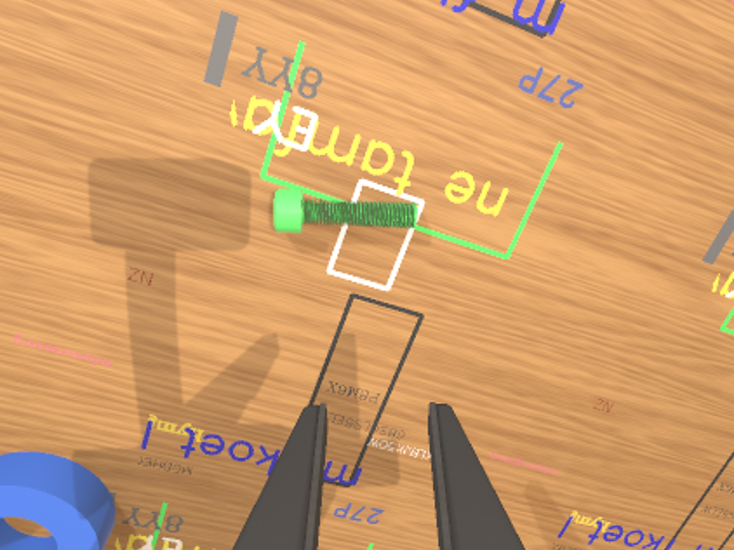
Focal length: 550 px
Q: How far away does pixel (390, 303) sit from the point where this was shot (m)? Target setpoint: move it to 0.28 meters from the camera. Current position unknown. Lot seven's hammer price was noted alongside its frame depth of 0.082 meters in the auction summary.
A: 0.221 meters
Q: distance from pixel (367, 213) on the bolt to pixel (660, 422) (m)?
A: 0.176 meters
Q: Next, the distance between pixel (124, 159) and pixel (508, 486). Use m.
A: 0.221 meters
